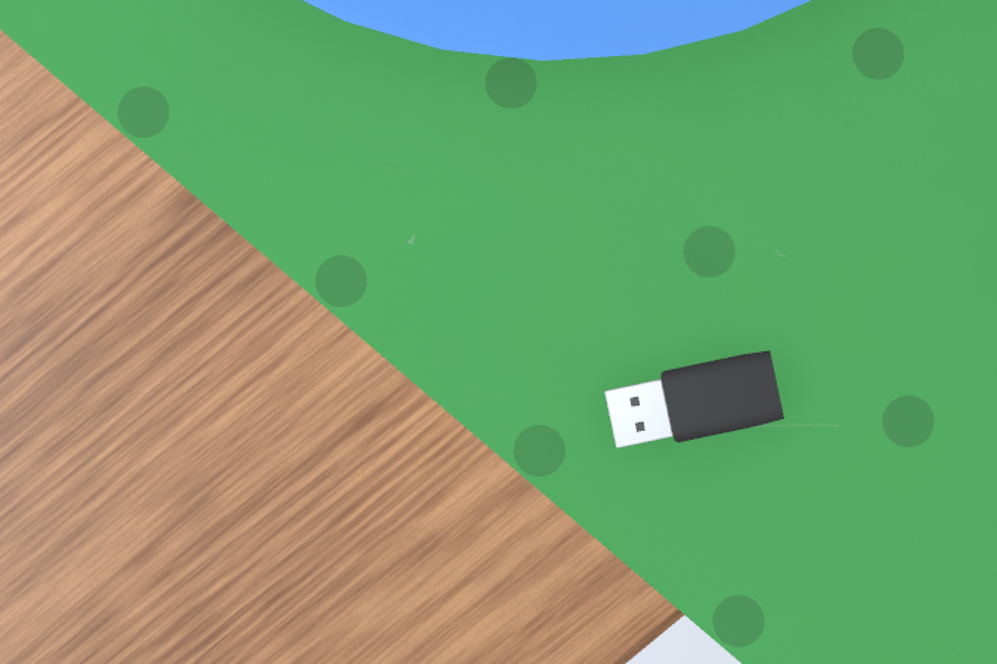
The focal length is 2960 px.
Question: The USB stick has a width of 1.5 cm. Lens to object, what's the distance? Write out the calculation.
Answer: Real size = 1.5 cm (given)
Edges: (686, 366), (701, 437)
Apparent size = sqrt((701 - 686)^2 + (437 - 366)^2) = 73 px
Distance from the camera = focal length * real size / apparent size = 2960 * 1.5 / 73 = 60.8 cm
